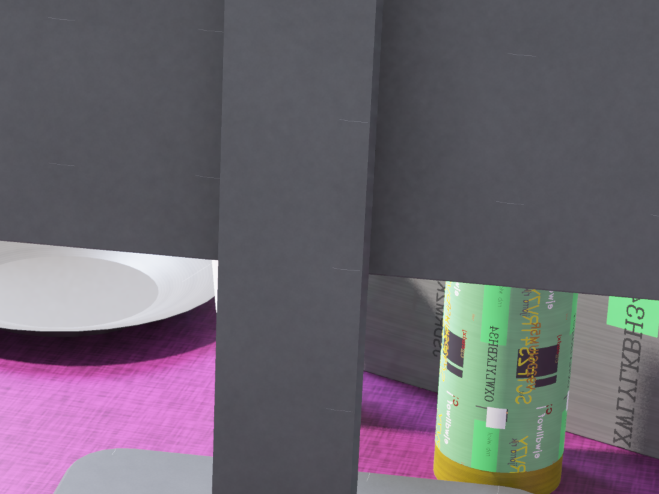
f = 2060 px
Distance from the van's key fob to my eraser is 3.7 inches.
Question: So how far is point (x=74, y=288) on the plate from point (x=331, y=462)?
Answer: 14.5 inches

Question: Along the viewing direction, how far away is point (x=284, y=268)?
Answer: 30.6 inches

